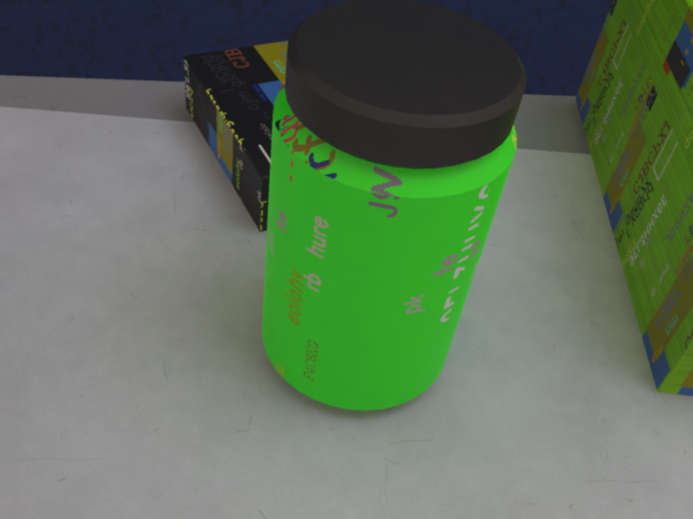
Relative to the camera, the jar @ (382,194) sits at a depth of 175 millimetres.
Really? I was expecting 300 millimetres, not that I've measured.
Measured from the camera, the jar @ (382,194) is 175 millimetres away.
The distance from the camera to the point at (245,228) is 299 millimetres.
